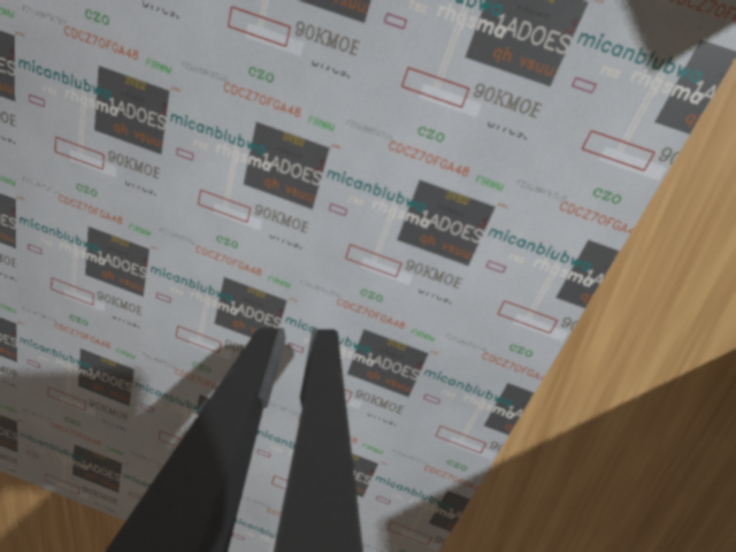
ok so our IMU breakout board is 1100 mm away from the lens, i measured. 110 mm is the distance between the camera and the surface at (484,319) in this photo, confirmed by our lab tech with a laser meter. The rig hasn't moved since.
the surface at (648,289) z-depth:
101 mm
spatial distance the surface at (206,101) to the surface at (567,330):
138 mm
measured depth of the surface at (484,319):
110 mm
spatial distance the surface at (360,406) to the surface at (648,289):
104 mm
